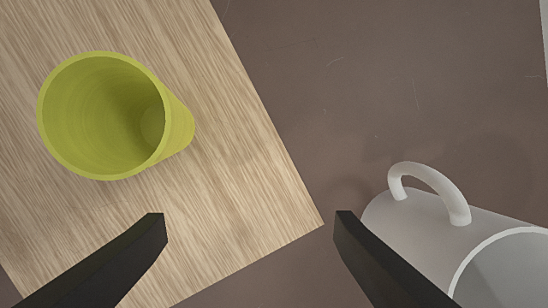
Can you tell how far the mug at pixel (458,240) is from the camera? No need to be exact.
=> ~0.12 m
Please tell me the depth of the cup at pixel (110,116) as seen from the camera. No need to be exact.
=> ~0.15 m
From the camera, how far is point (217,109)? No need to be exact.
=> ~0.19 m
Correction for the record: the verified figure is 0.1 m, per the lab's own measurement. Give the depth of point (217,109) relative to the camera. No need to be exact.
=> 0.1 m
